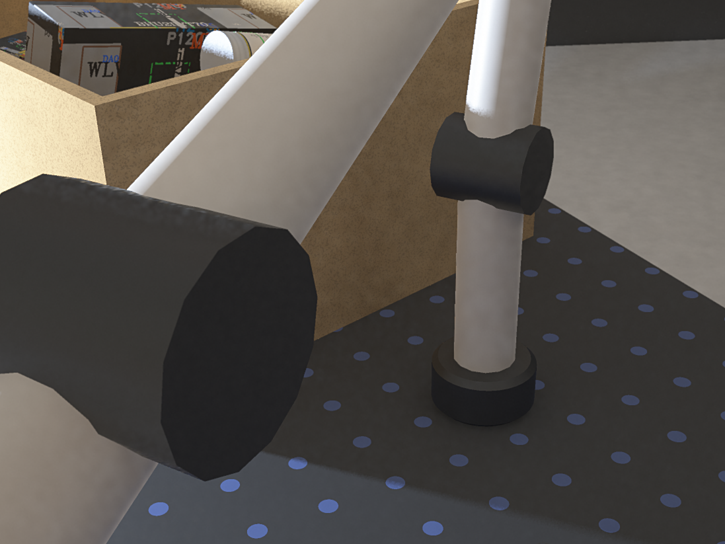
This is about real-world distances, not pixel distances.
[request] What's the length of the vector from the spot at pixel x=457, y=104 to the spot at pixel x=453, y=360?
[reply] about 21.5 cm
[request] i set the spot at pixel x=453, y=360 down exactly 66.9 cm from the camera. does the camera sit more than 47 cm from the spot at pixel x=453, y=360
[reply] yes
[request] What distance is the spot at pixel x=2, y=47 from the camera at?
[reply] about 92.8 cm
